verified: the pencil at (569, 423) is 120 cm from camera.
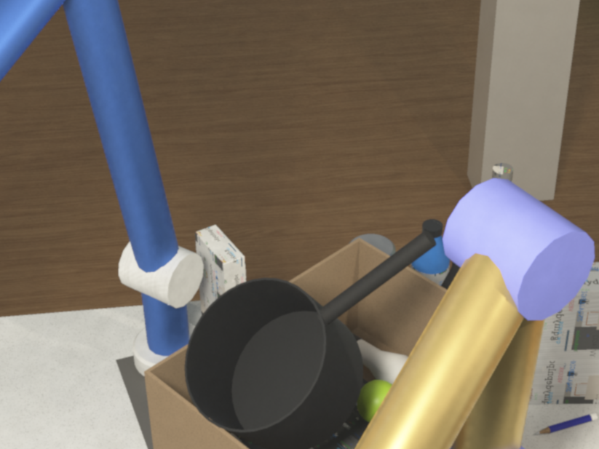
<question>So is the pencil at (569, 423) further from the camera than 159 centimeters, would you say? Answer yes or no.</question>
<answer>no</answer>
